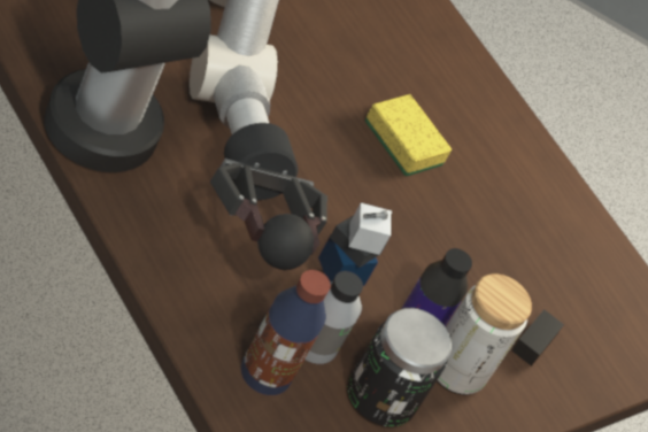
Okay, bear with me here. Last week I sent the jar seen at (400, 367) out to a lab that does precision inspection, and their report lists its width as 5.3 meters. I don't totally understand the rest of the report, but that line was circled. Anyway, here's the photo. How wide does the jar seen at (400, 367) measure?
5.3 meters can't be right. It looks like about 0.08 meters.
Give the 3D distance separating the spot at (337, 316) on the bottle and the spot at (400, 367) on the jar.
Approximately 0.09 meters
